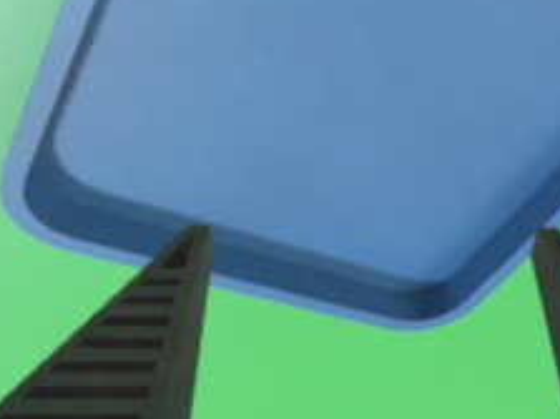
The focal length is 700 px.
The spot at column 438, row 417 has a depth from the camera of 14 inches.
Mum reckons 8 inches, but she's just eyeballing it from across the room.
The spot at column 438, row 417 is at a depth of 14 inches.
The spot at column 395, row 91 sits 8 inches from the camera.
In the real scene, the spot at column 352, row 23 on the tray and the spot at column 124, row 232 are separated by 4 inches, point to point.
